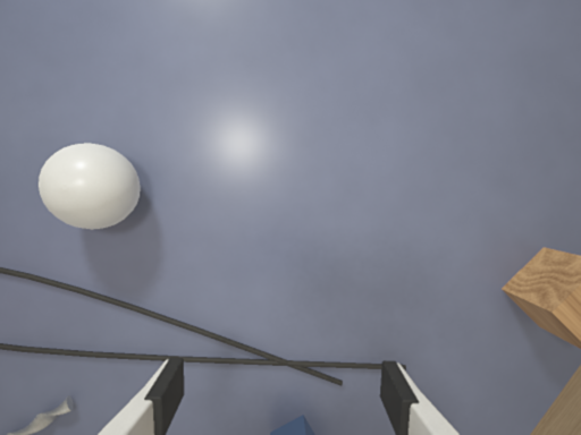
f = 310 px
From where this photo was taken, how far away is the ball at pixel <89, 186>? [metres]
0.185 m
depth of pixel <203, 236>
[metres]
0.245 m
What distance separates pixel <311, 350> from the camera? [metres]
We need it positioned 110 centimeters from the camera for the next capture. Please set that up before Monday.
0.258 m
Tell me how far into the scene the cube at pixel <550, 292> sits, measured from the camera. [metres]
0.223 m
